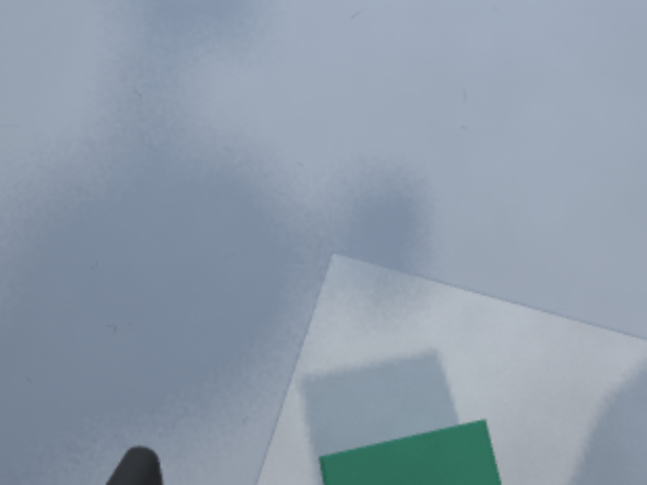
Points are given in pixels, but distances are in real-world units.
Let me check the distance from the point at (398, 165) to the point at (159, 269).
The point at (398, 165) and the point at (159, 269) are 0.102 m apart.
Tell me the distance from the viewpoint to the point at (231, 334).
The depth of the point at (231, 334) is 0.275 m.
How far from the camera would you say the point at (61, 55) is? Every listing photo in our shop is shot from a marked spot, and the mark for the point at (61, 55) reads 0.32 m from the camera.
The point at (61, 55) is at a depth of 0.32 m.
